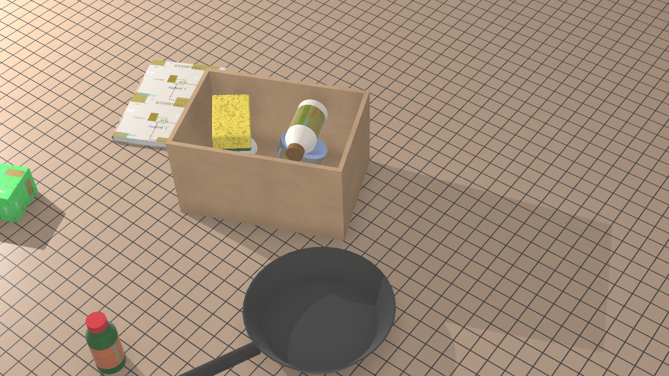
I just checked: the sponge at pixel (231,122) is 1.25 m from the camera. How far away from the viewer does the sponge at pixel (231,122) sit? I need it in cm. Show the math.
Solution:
Depth ≈ 125.0 cm (from the question)
No estimate is needed, so the answer is 125.0 cm.
